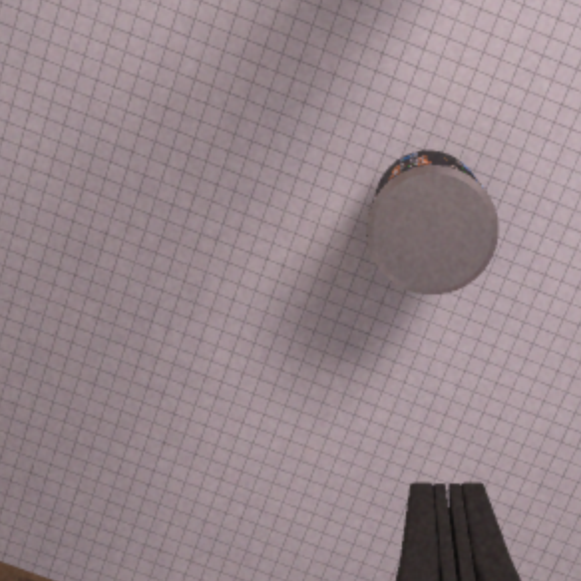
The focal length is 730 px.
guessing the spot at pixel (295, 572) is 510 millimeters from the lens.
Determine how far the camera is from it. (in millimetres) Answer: 592
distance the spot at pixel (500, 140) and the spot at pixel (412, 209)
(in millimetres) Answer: 129
